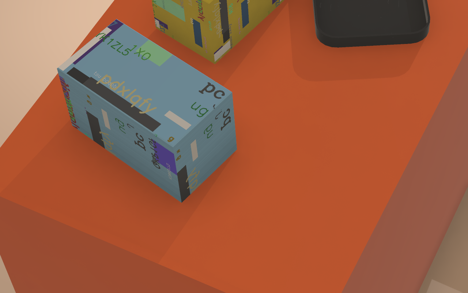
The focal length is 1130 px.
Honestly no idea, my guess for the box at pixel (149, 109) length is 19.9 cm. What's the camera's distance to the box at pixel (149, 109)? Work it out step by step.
Physical size: about 14.9 cm
Endpoints: (74, 54), (225, 160)
Size in pixels = sqrt((225 - 74)^2 + (160 - 54)^2) = 184 px
Depth = focal length * physical size / size in pixels = 1130 * 14.9 / 184 = 91.5 cm
